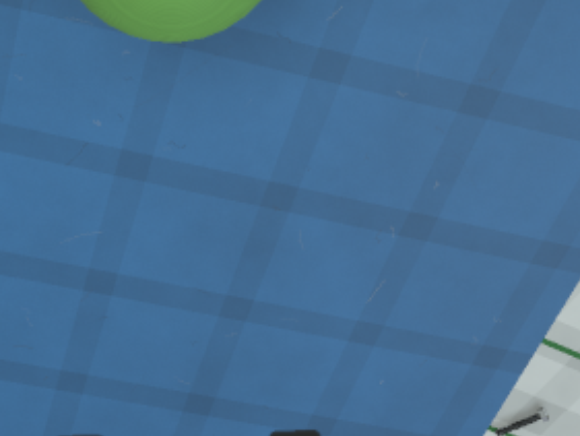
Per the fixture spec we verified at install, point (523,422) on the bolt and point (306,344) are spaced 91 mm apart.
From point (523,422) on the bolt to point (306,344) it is 91 mm.
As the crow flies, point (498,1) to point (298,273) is 108 mm.
